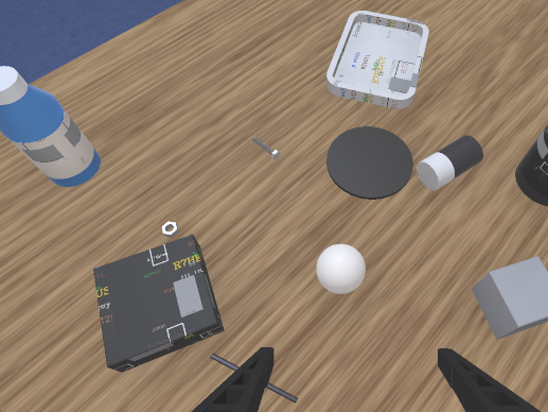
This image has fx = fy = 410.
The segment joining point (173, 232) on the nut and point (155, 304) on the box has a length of 78 mm.
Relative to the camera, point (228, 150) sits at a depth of 455 mm.
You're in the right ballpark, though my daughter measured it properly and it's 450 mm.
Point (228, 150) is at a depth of 450 mm.
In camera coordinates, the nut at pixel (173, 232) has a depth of 400 mm.
